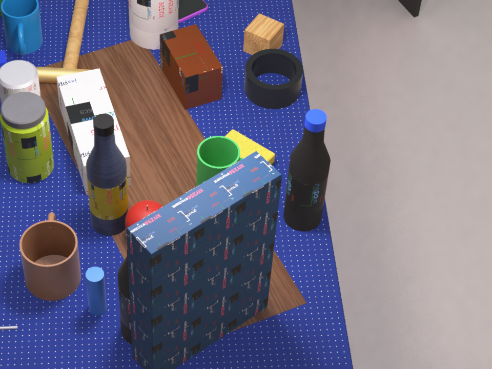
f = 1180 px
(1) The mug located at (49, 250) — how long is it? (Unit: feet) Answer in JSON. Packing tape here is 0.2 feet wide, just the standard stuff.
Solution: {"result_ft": 0.4}
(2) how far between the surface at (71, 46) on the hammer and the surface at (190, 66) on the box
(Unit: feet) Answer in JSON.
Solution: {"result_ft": 0.8}
